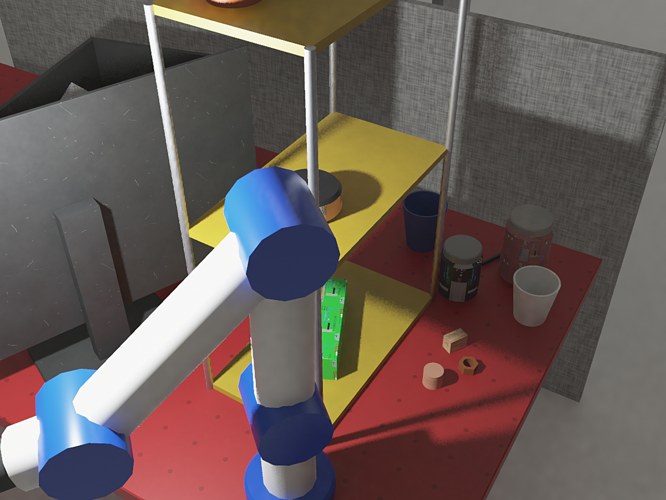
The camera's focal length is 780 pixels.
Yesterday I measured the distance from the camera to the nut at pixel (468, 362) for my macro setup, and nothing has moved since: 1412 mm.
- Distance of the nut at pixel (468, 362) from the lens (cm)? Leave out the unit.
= 141.2
